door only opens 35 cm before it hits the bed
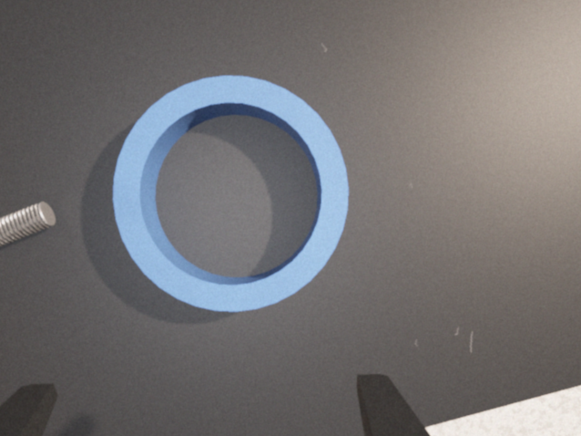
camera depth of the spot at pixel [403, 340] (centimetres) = 22
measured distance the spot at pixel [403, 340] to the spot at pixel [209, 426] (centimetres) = 10
